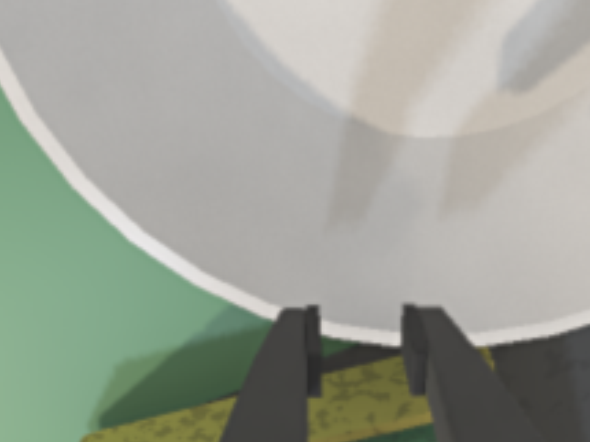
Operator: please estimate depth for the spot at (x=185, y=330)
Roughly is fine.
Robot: Its depth is about 7 inches.
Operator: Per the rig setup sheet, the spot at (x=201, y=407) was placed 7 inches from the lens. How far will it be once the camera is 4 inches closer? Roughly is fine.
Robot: That would be 3 inches.
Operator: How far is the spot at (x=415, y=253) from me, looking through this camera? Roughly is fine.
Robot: The depth is 6 inches.
